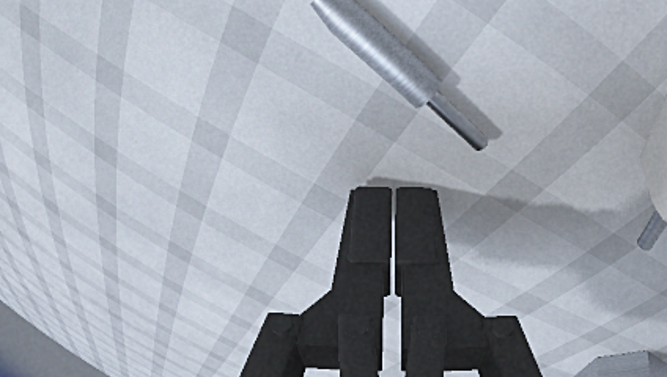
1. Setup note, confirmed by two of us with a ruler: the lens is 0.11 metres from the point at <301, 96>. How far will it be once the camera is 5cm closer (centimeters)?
6cm
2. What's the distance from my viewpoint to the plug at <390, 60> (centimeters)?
8.6cm
